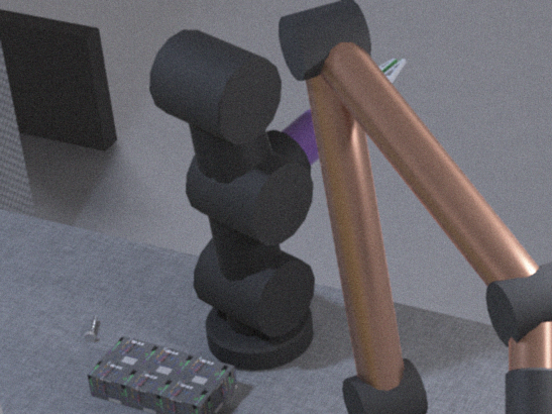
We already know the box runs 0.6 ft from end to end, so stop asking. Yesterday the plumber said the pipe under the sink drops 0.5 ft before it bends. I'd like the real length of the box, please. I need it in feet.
0.6
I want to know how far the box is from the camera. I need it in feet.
8.3
